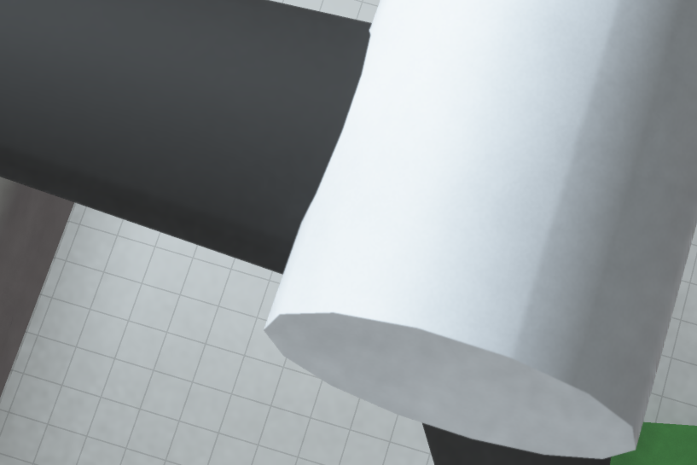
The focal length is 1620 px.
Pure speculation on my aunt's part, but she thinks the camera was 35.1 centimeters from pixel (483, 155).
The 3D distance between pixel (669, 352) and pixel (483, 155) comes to 74.6 centimeters.
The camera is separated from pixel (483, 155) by 36 centimeters.
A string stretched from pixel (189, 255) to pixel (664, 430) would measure 33.4 centimeters.
